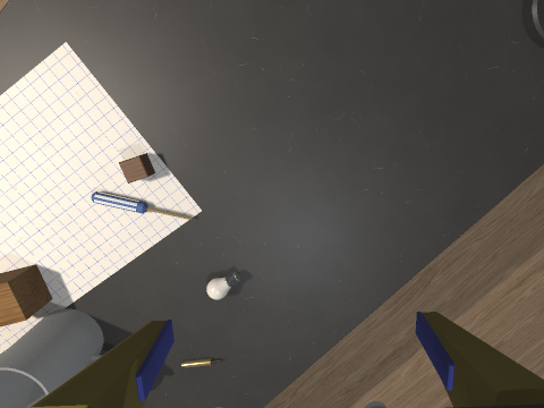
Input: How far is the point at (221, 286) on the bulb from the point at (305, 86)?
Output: Approx. 25.5 cm
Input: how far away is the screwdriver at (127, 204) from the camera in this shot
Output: Approx. 44 cm
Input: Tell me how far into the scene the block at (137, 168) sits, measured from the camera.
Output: Approx. 41.7 cm
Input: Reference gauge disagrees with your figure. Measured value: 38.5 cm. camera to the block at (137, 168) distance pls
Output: 38.5 cm
